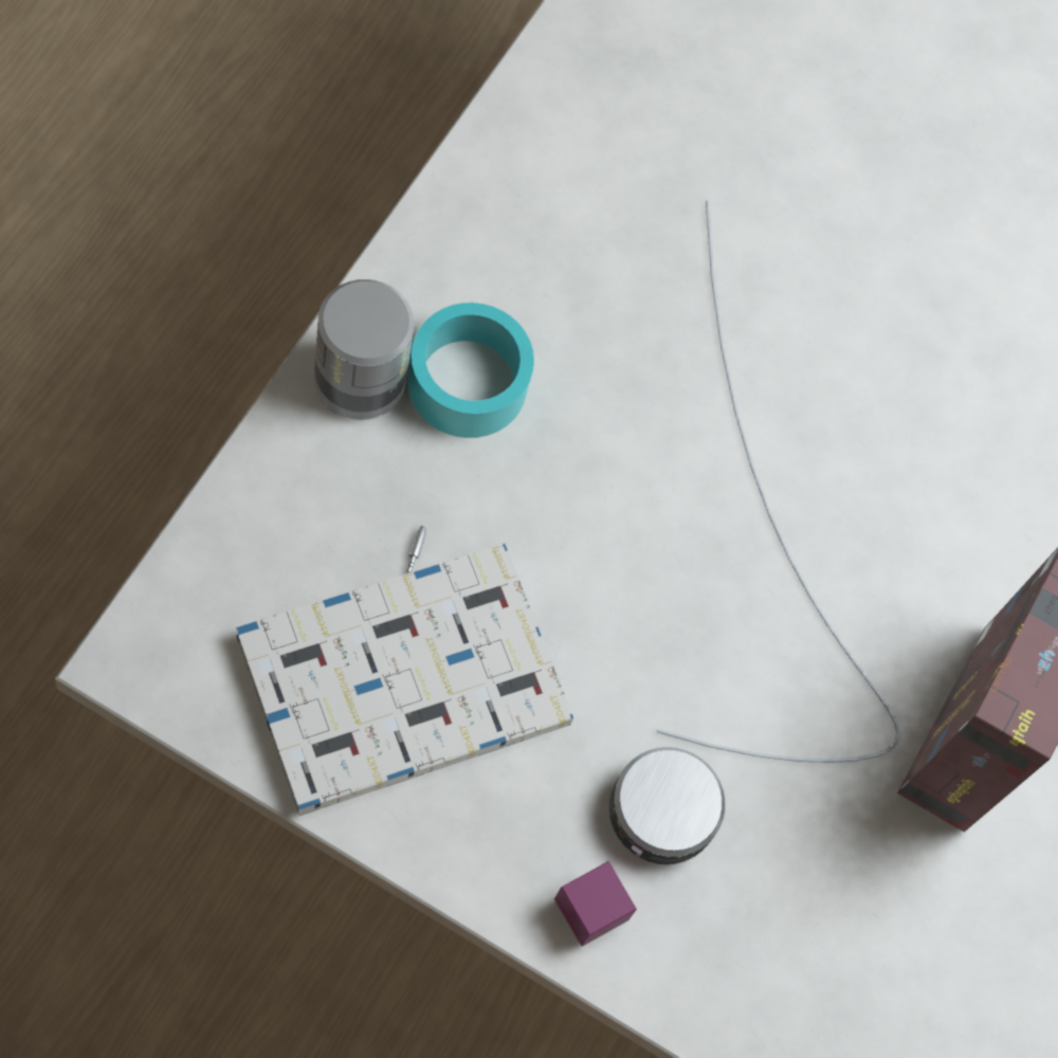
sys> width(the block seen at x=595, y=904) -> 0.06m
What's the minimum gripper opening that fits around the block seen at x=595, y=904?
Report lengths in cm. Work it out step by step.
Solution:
True size = 6.0 cm (your figure)
No estimate is needed, so the answer is 6.0 cm.
